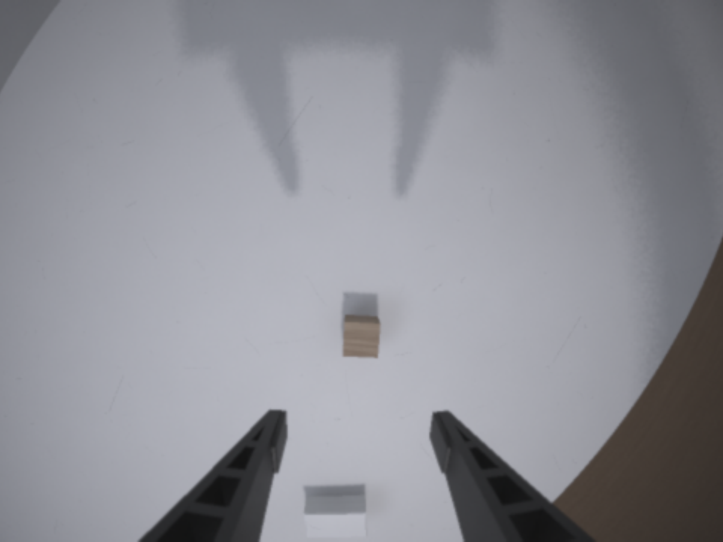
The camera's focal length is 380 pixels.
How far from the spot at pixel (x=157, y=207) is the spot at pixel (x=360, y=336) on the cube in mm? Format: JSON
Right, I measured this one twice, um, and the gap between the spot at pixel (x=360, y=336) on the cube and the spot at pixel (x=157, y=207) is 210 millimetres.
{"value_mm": 210}
